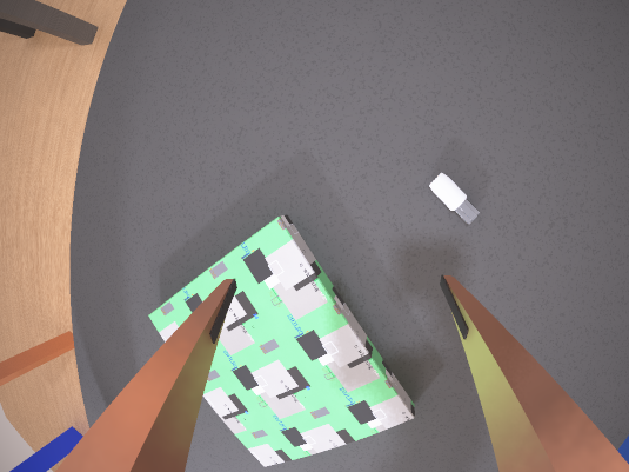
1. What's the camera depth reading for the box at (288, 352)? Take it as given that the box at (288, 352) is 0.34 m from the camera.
Depth: 0.34 m.
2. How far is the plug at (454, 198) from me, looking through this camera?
0.29 m from the camera.
